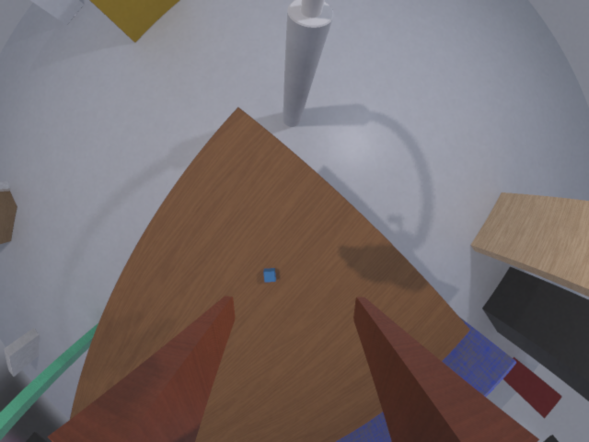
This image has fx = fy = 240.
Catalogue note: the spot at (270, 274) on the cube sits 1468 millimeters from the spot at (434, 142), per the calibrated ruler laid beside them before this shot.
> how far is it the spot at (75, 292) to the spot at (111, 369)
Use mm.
1539 millimeters
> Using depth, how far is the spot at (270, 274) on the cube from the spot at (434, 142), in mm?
1468 millimeters
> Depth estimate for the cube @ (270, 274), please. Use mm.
445 millimeters
